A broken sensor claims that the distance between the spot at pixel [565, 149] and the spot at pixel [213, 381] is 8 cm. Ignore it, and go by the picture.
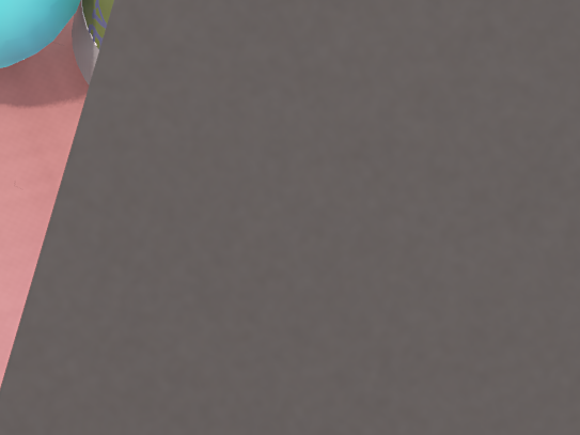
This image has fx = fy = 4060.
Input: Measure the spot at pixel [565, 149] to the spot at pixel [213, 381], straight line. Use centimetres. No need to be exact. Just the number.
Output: 10
